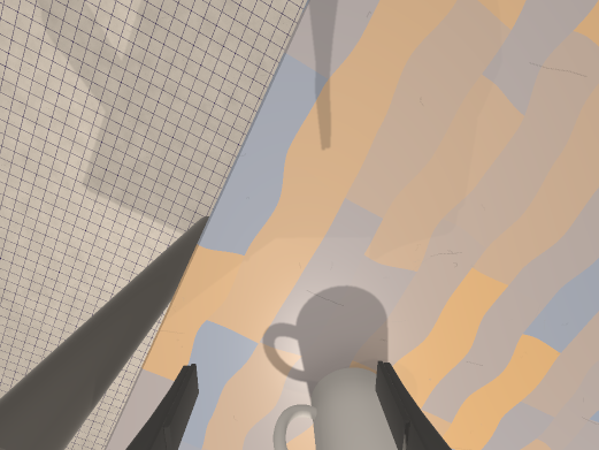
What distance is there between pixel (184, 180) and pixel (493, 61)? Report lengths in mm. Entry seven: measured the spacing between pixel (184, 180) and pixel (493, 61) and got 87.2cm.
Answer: 872 millimetres
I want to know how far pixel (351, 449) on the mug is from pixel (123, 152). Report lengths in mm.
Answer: 968 millimetres
